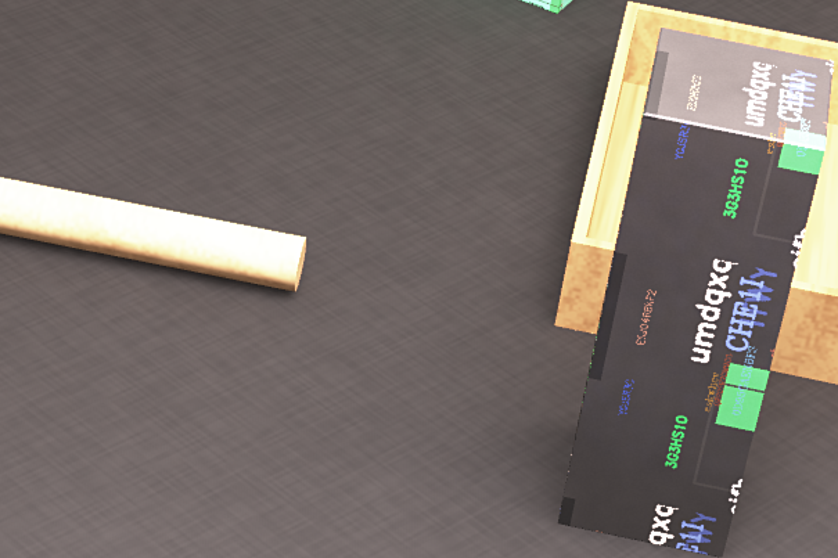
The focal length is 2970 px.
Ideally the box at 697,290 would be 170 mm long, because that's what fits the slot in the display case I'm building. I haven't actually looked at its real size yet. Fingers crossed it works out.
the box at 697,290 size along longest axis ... 212 mm
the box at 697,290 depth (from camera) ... 1159 mm
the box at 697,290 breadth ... 69 mm
